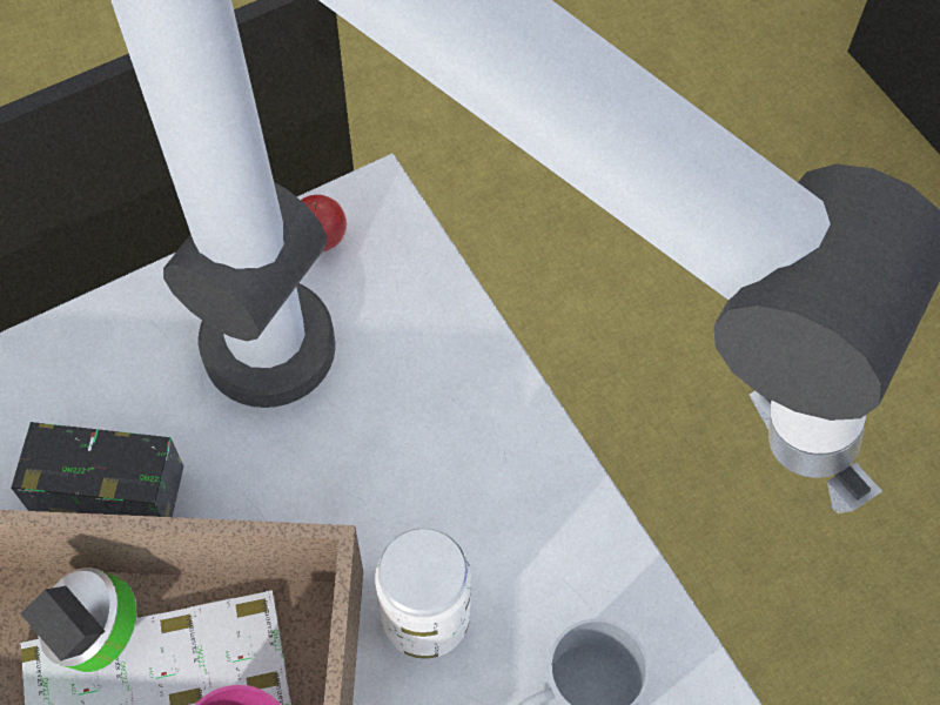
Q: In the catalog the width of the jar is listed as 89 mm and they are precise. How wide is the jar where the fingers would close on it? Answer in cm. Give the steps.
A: Actual size ≈ 8.9 cm, as given
Answer: 8.9 cm
